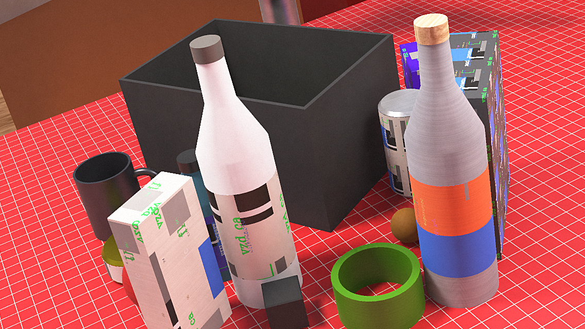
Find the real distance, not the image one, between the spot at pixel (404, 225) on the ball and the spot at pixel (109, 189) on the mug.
Approximately 36.9 cm
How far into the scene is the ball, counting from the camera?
Approximately 92.3 cm
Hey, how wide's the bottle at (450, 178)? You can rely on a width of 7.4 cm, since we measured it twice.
7.4 cm
